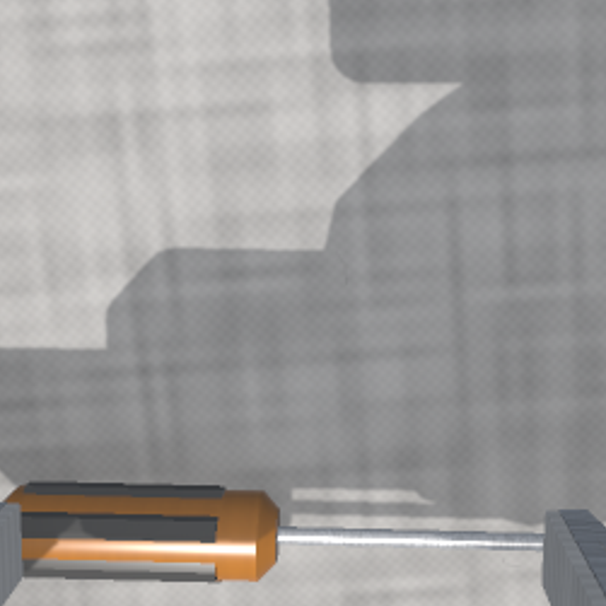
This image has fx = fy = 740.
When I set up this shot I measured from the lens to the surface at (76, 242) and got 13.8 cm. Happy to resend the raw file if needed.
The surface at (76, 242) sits 13.8 cm from the camera.
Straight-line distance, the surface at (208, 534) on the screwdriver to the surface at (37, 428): 4.1 cm.
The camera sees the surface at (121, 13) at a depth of 12.6 cm.
